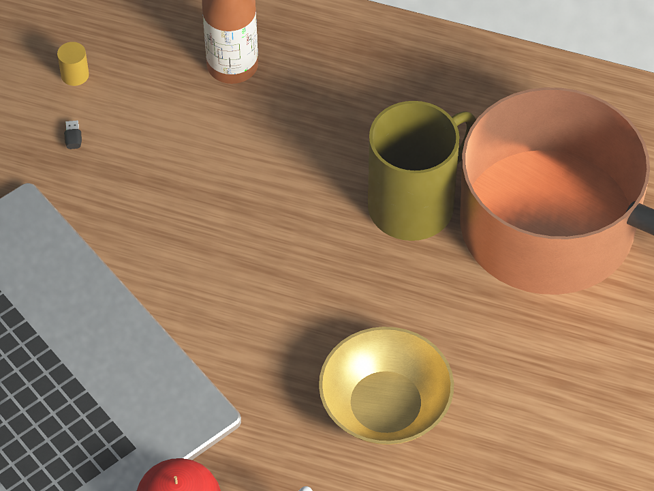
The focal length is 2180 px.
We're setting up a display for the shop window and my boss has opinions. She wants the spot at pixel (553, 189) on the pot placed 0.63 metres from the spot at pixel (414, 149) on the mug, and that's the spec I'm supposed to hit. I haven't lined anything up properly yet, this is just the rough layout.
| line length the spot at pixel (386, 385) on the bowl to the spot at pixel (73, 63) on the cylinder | 0.46 metres |
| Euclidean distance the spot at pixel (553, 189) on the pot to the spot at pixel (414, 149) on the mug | 0.14 metres |
